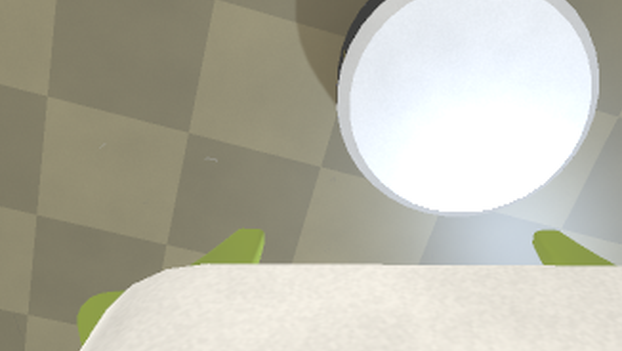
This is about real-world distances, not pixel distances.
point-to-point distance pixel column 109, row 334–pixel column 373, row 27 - 13cm
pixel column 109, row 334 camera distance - 7cm
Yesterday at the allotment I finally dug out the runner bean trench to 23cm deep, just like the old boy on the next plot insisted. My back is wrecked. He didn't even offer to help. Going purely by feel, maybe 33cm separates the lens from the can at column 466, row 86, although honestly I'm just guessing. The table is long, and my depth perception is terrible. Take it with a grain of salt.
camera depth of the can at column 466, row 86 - 18cm
